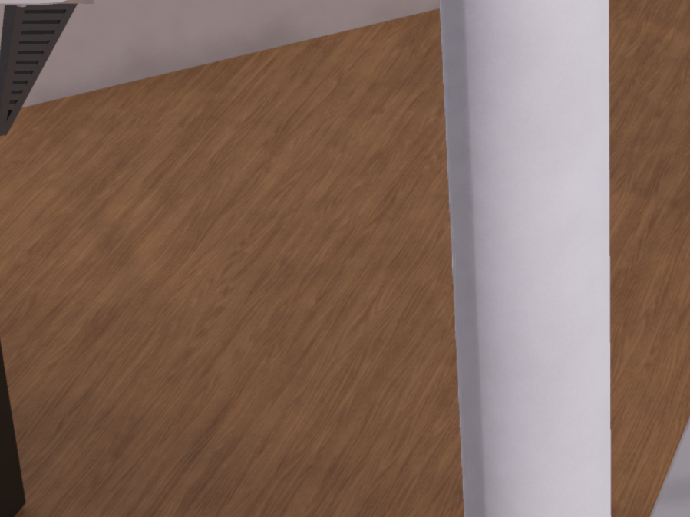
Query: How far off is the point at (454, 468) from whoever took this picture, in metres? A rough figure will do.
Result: 2.74
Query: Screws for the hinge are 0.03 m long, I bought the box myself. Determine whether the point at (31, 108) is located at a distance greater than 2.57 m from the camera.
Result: Yes
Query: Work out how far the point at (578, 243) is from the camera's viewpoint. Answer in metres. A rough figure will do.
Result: 0.61
